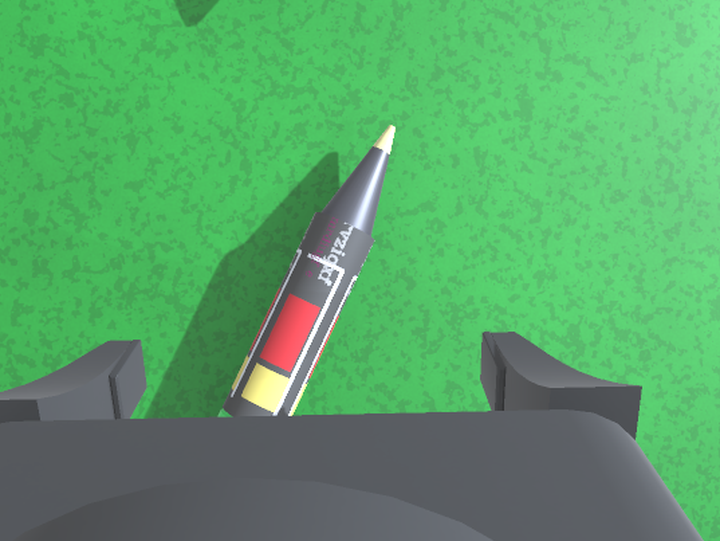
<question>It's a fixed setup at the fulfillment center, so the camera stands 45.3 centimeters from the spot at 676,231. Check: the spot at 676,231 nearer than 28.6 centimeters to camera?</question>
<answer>nope</answer>
